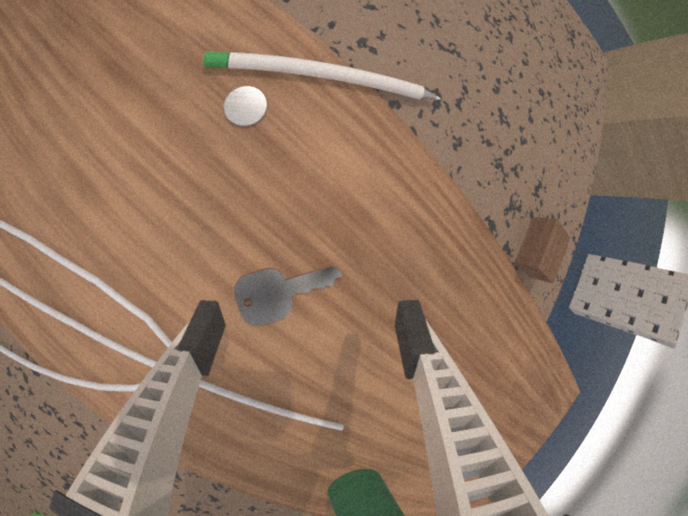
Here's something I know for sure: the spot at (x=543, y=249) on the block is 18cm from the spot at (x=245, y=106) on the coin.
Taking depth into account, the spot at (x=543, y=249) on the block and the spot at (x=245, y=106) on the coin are 18cm apart.
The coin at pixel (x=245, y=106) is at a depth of 11.1cm.
